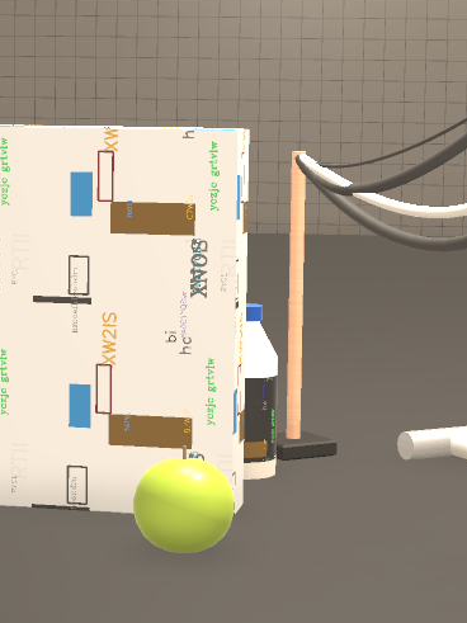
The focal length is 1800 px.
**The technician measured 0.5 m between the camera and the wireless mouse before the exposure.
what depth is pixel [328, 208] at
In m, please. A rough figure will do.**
Depth: 4.5 m.

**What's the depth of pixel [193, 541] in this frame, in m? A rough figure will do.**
The camera is 1.3 m from pixel [193, 541].

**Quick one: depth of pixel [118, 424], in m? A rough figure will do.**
It's about 1.5 m away.

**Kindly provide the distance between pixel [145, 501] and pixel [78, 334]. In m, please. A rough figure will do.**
roughly 0.2 m

